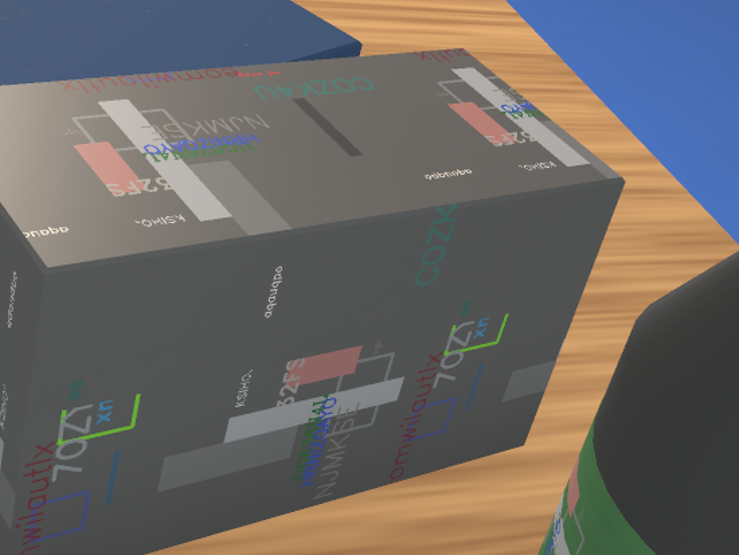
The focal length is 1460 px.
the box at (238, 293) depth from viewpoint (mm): 268
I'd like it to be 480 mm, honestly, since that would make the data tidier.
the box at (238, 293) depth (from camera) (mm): 268
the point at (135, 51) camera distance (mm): 374
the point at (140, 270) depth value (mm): 251
